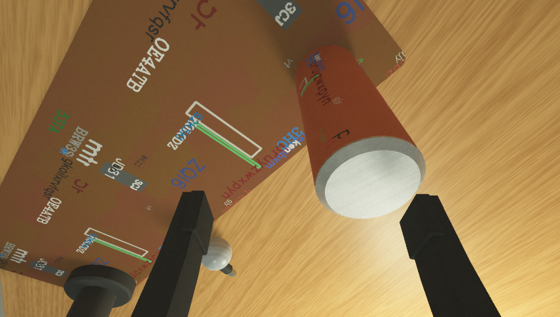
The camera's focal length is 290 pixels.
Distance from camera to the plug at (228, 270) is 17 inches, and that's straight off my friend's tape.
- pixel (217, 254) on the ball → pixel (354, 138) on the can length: 11.4 inches
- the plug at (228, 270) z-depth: 17 inches
